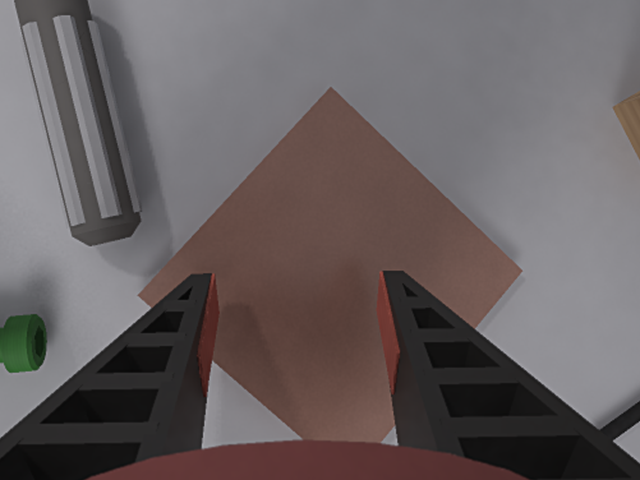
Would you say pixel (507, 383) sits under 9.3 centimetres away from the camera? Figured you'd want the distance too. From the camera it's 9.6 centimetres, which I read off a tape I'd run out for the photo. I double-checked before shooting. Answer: no
